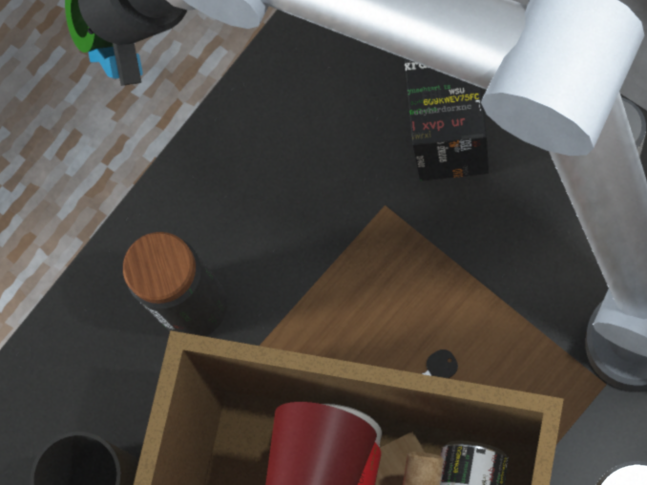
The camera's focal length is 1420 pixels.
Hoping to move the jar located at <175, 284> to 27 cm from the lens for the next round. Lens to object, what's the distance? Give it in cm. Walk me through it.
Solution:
Actual size: about 5.8 cm
Edge pixels: (149, 311), (201, 259)
Size in the image = sqrt((201 - 149)^2 + (311 - 259)^2) = 74 px
Distance = focal length * actual size / size in the image = 1420 * 5.8 / 74 = 111.3 cm
